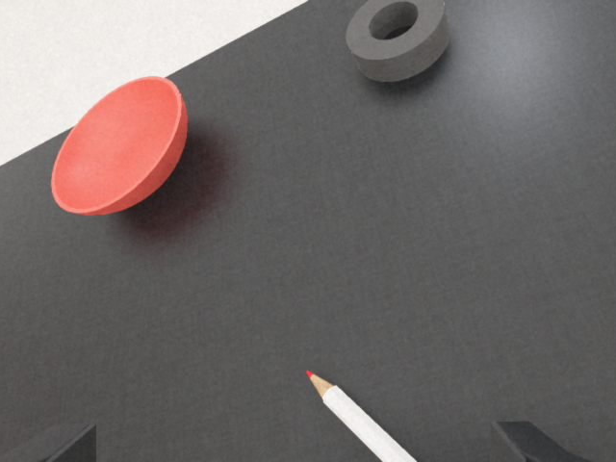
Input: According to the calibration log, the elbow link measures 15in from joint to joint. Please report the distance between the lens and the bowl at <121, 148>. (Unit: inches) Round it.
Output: 15
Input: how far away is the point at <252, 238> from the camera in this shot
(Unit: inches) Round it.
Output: 11
